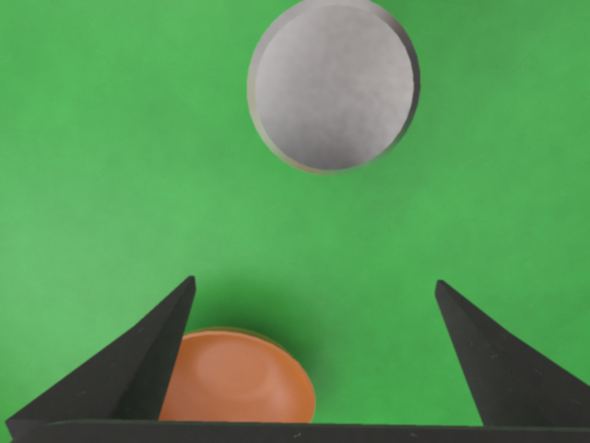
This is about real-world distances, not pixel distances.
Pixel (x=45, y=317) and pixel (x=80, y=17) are 26 cm apart.
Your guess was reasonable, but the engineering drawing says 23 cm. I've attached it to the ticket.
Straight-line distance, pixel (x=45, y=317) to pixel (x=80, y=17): 23 cm.
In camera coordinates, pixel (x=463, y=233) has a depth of 28 cm.
